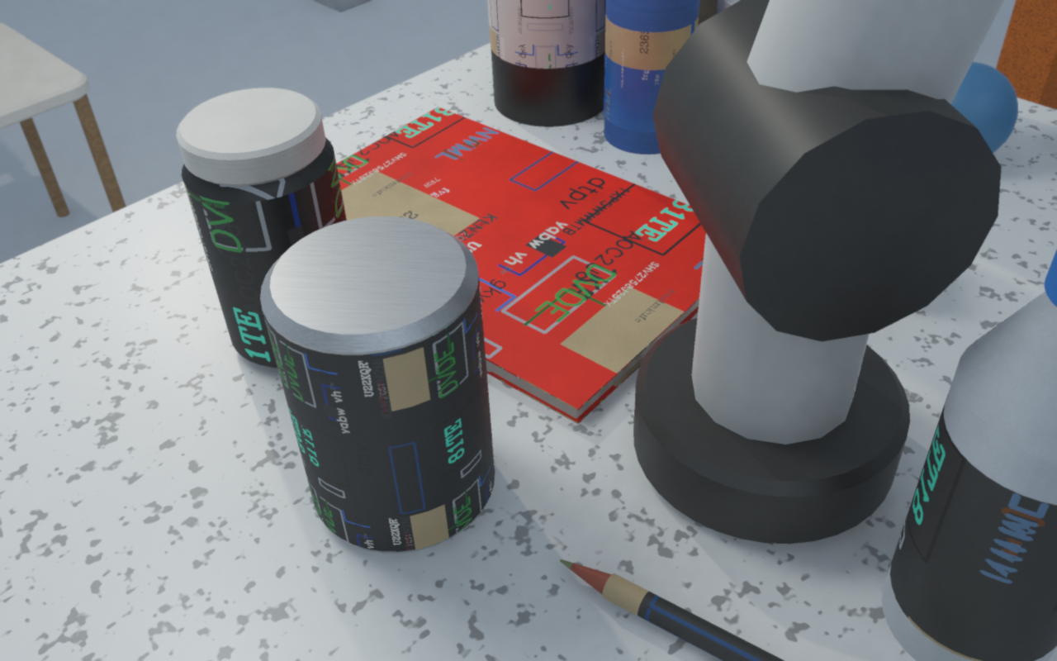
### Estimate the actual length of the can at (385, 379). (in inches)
4.9

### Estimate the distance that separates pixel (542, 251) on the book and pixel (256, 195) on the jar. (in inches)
6.4

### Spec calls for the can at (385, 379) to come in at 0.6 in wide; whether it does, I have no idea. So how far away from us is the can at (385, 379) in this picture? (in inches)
12.5

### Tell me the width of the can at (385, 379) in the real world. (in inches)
2.8

